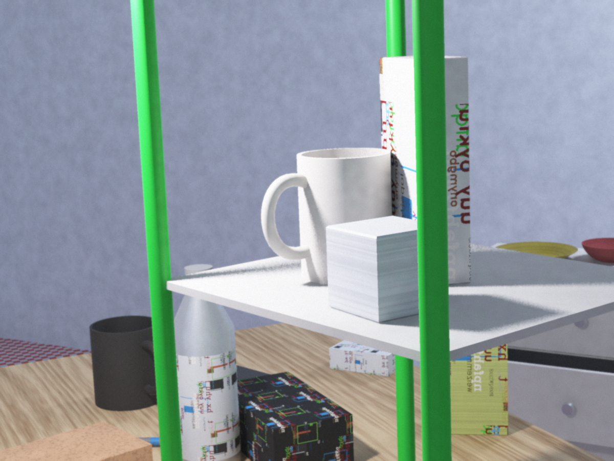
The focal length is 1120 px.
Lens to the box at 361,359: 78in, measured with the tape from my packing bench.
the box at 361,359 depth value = 78in
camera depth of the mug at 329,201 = 42.8in
